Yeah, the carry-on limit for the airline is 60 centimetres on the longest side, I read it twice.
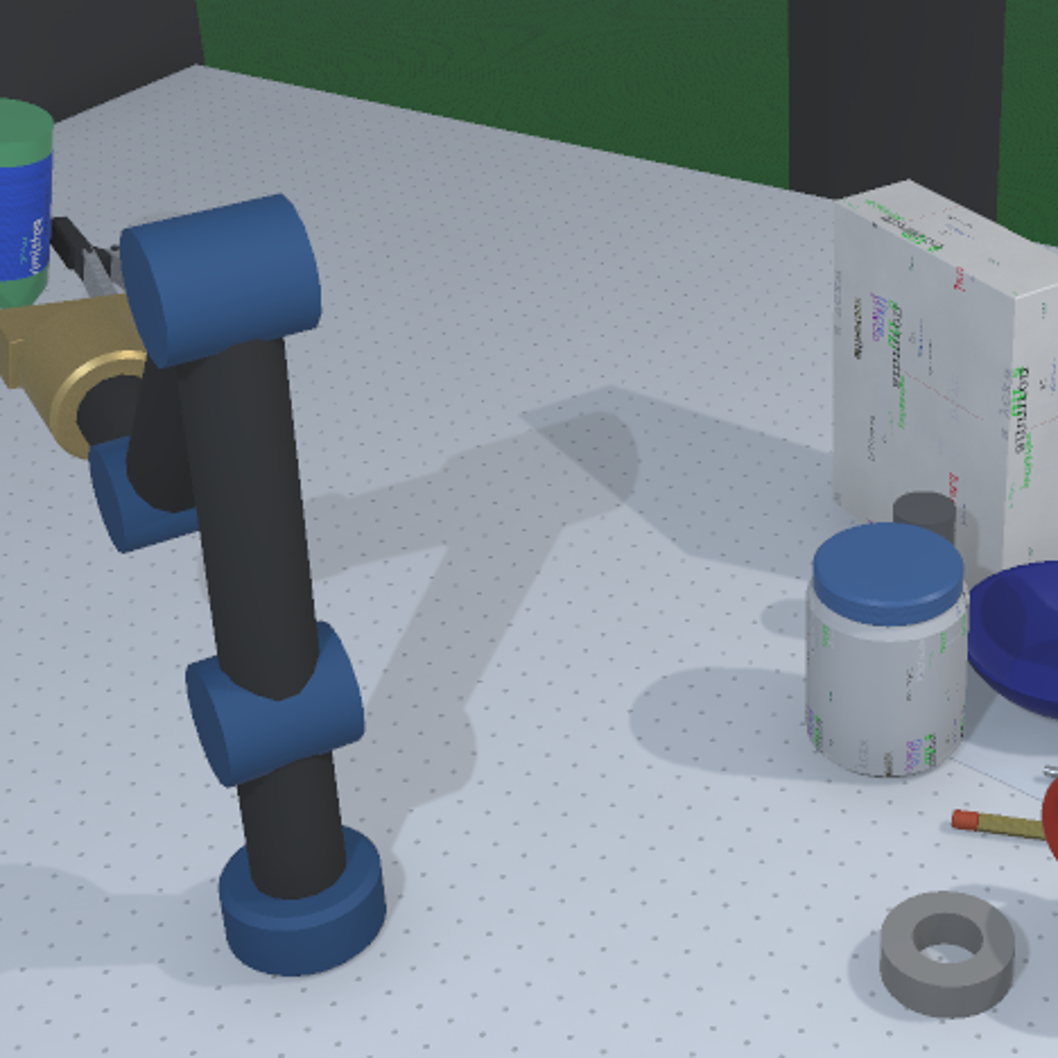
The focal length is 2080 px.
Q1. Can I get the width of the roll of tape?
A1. 5.9 centimetres

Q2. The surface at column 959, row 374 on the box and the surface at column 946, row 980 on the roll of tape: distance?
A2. 35.6 centimetres

